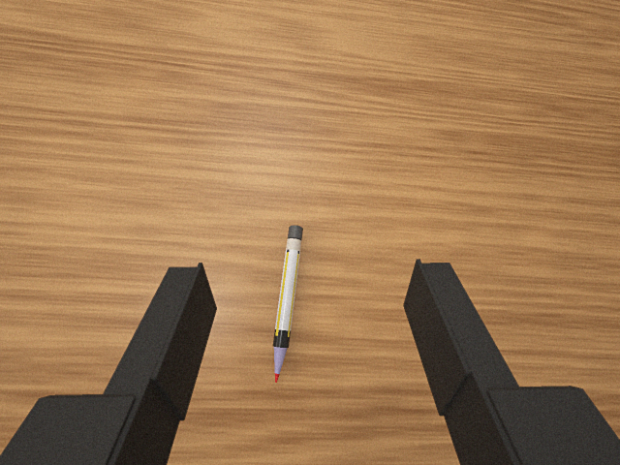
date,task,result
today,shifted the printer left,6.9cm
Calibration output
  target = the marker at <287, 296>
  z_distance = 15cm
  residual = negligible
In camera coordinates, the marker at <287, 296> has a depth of 15cm.
